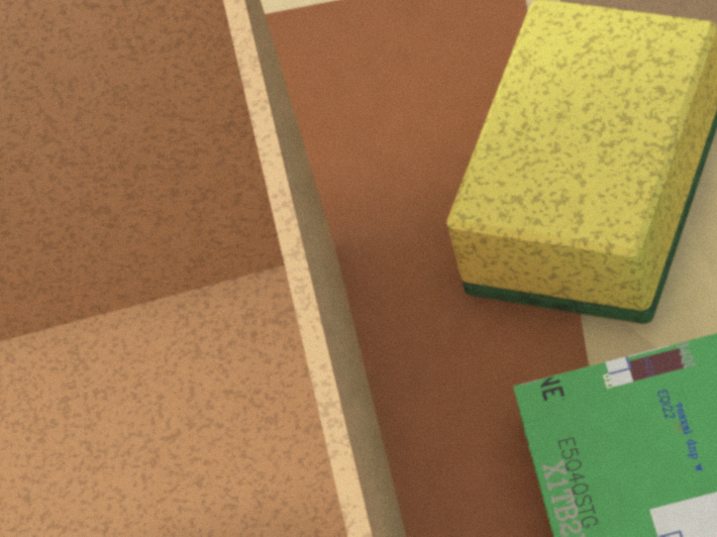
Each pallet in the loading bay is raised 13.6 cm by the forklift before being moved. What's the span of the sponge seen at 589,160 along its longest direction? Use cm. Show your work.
Depth ~ 101.1 cm
Edges: (538, 306), (636, 11)
Apparent size = sqrt((636 - 538)**2 + (306 - 11)**2) = 311 px
Focal length ~ 3260 px
Physical size = depth * apparent size / focal length = 101.1 * 311 / 3260 = 9.6 cm
